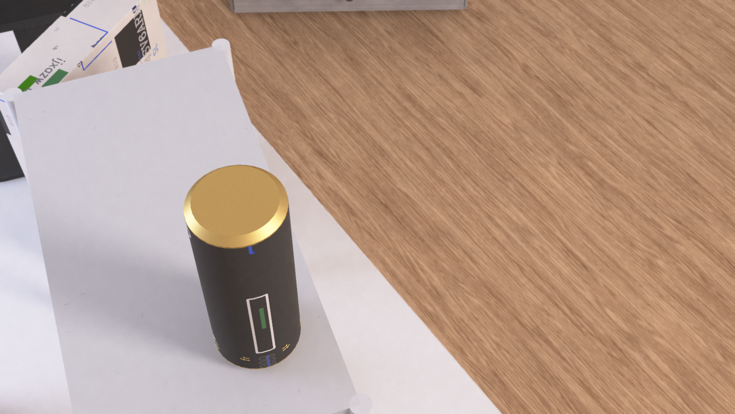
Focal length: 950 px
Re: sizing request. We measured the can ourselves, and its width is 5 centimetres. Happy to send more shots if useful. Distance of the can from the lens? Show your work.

Actual span = 5.0 cm (given)
Edge pixels: (198, 271), (294, 262)
Span in pixels = sqrt((294 - 198)^2 + (271 - 262)^2) = 96 px
Depth = focal length * actual span / span in pixels = 950 * 5.0 / 96 = 49.5 cm
